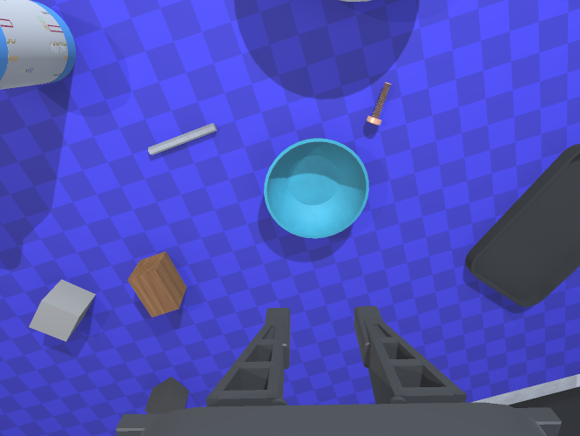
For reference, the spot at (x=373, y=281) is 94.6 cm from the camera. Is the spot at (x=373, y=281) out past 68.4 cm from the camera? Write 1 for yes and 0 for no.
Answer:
1
